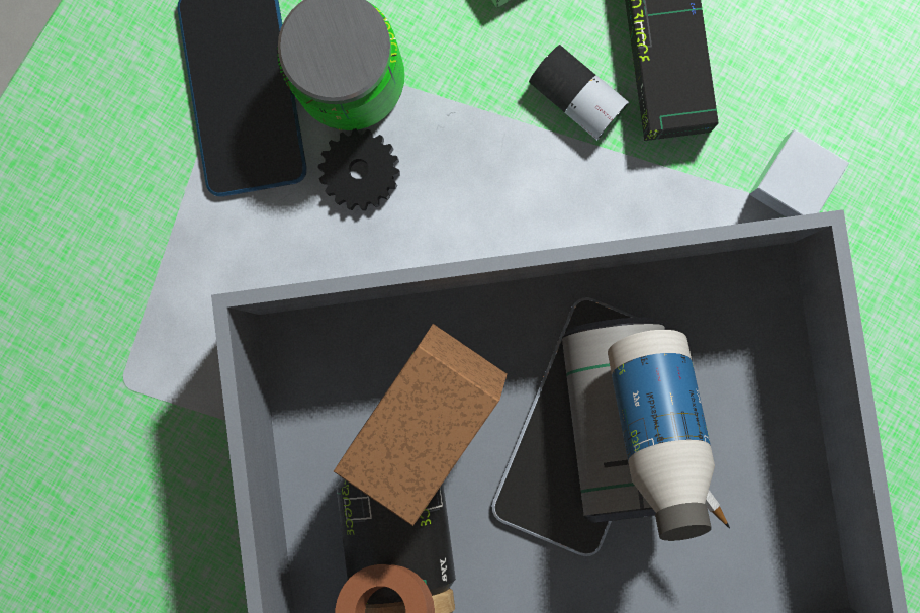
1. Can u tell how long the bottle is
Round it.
Around 12 centimeters, longest side.
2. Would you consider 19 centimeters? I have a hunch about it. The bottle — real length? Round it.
My estimate is 12 centimeters.
